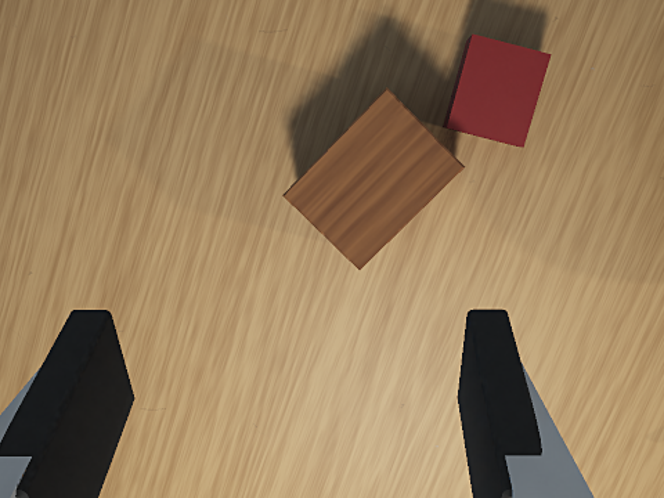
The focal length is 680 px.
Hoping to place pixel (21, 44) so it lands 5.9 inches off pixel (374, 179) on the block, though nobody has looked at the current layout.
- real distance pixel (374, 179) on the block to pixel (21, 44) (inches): 8
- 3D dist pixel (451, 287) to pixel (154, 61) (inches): 7.7
